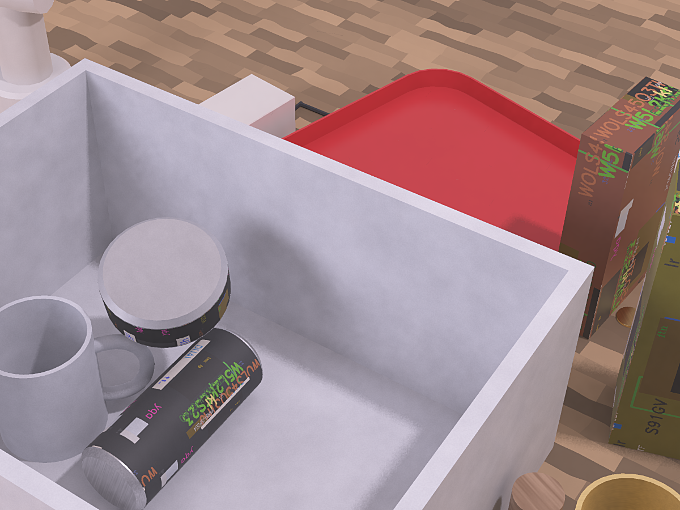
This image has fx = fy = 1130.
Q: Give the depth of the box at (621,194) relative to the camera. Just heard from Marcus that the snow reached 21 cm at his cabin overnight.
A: 76 cm
